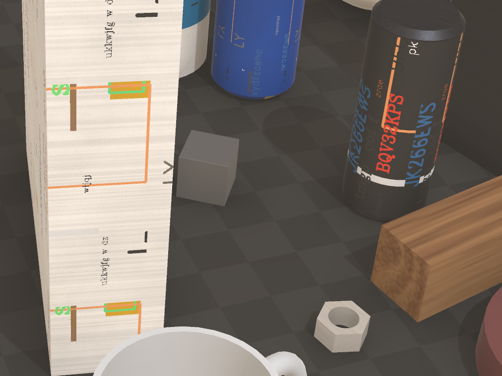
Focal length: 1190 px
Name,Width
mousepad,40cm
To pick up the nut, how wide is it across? 2.7cm.
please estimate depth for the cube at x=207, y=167 72.1cm.
